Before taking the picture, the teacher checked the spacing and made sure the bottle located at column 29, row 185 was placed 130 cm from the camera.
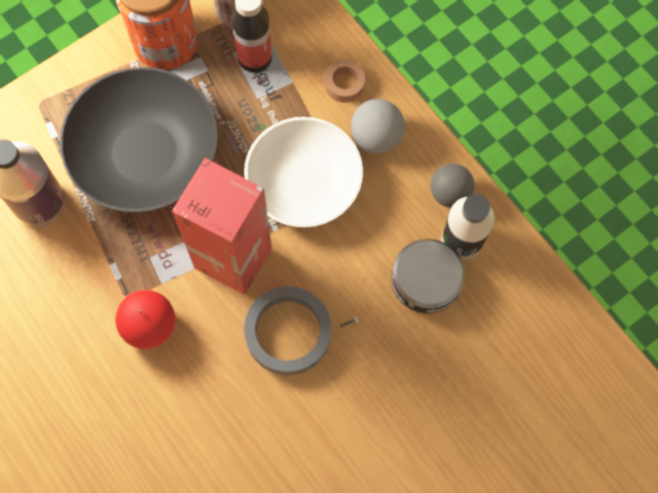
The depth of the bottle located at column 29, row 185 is 130 cm.
